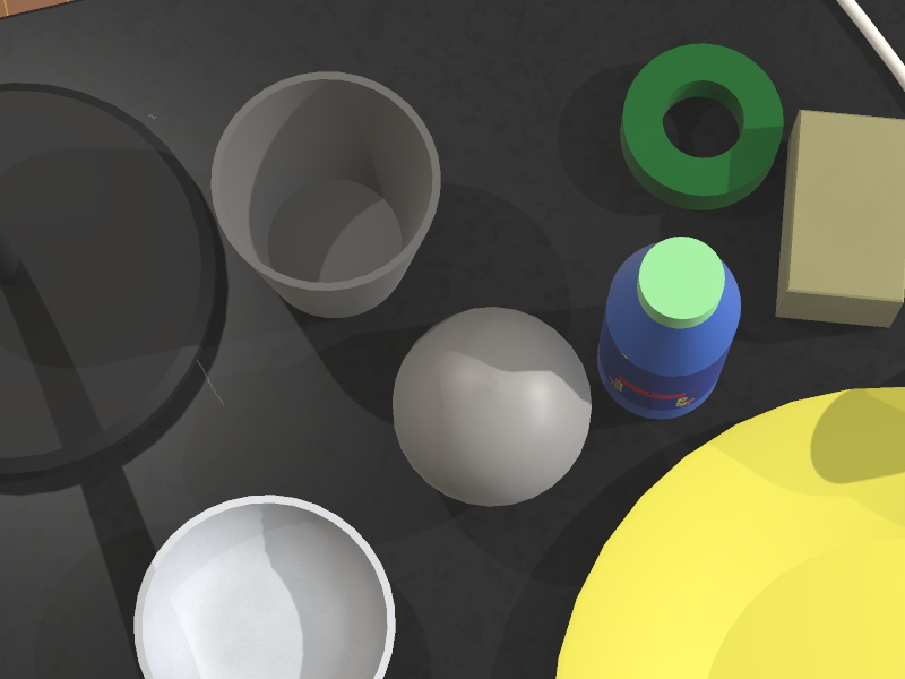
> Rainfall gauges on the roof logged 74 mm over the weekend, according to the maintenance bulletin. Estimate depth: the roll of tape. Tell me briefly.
Roughly 1113 mm from the viewpoint.
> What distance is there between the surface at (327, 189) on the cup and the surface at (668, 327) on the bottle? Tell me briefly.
Somewhere around 177 mm.
